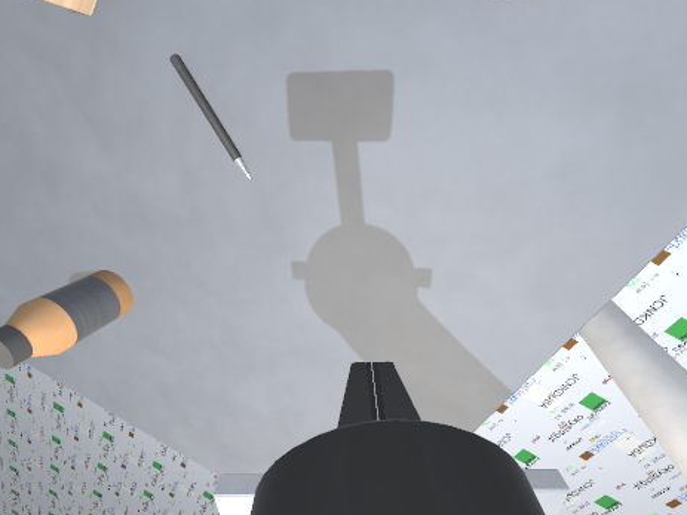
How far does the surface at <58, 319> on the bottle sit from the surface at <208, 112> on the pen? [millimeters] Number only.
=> 200
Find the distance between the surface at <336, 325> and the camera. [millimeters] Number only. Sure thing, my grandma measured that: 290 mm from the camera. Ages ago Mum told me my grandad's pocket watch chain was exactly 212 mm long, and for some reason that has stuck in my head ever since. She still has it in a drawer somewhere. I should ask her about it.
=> 290
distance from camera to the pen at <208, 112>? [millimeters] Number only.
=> 242
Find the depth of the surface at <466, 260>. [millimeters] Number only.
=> 243
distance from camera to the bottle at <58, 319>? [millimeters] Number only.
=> 269
